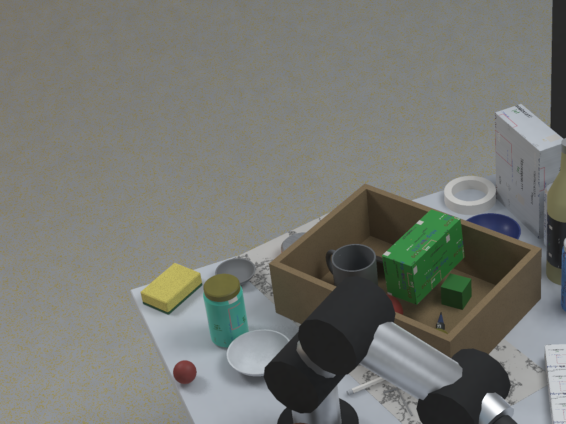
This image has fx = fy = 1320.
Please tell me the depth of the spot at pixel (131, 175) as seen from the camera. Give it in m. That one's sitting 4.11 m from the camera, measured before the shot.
4.11 m
